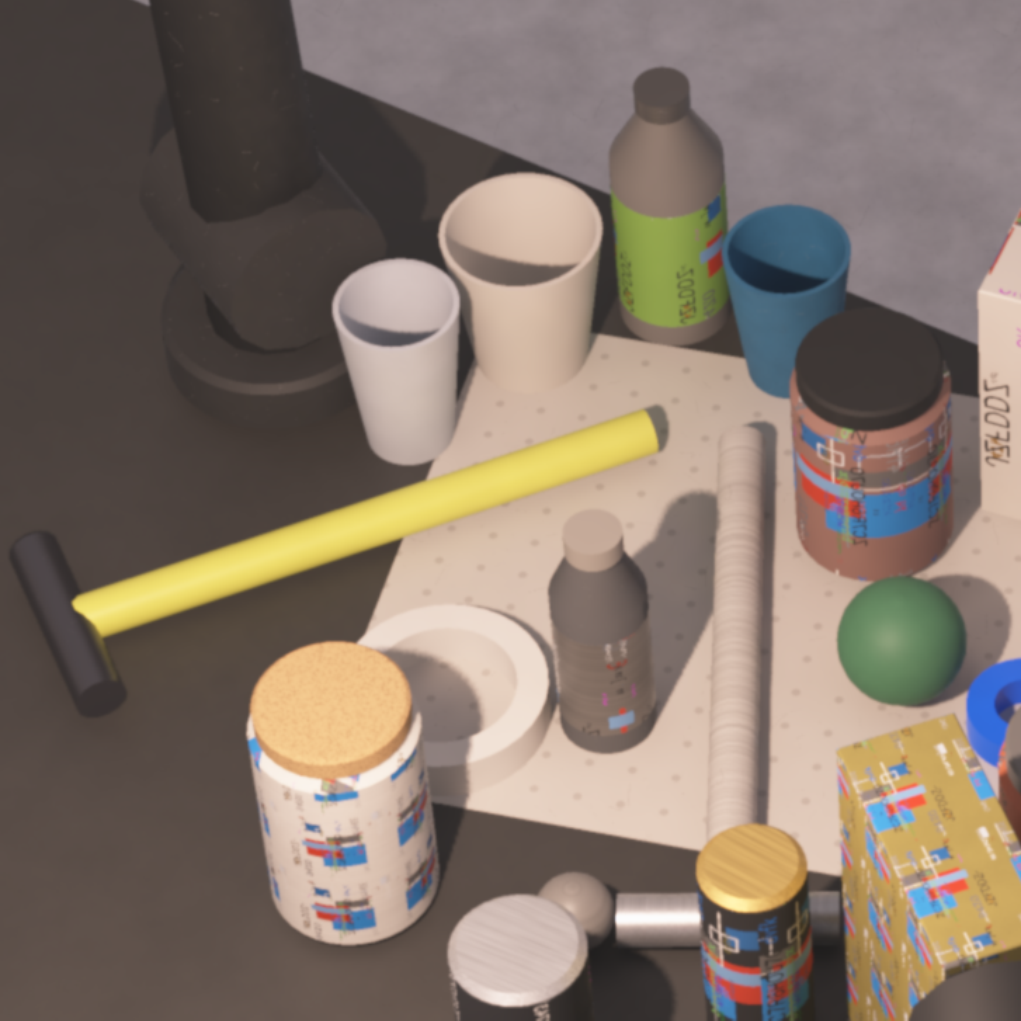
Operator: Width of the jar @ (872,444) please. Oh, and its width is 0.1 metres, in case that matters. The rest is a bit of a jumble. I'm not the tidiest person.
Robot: 0.1 metres
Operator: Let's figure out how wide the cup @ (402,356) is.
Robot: 0.07 metres
